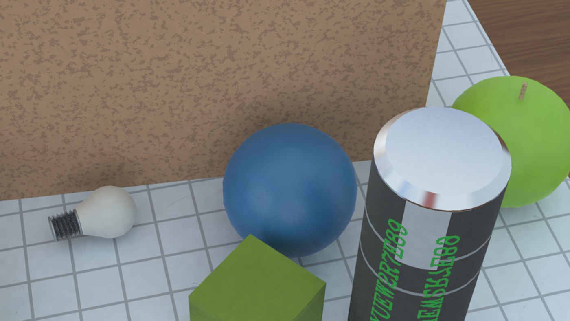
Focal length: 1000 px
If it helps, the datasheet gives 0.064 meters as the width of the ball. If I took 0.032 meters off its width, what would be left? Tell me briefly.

It works out to 0.032 meters.

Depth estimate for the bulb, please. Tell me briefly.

Relative to the camera, the bulb sits at a depth of 0.489 meters.

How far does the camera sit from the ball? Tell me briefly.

The camera sees the ball at a depth of 0.456 meters.

